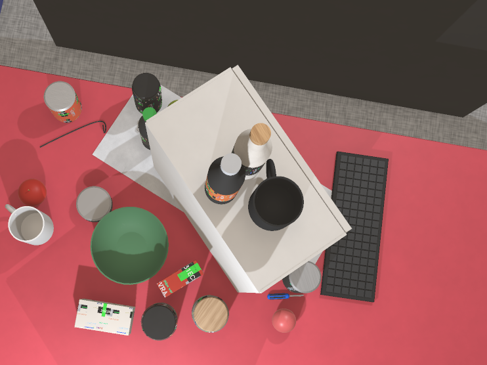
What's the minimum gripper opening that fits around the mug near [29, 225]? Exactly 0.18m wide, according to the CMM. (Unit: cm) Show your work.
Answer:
True span = 18.0 cm, as given
There's nothing to calculate: the width is 18.0 cm.
